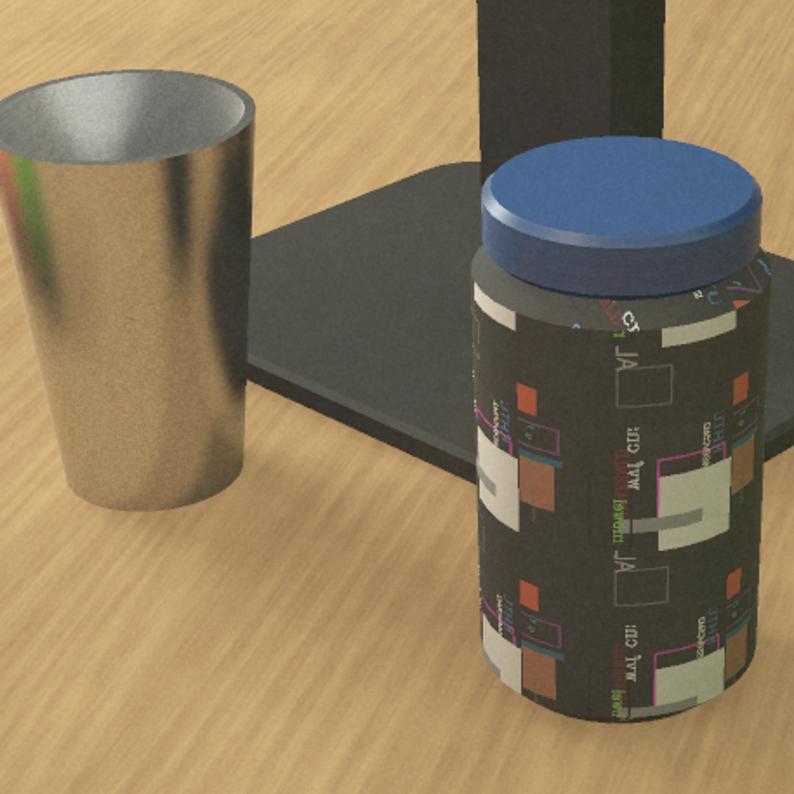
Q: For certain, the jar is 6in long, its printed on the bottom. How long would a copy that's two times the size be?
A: 12in
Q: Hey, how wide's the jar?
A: 3in
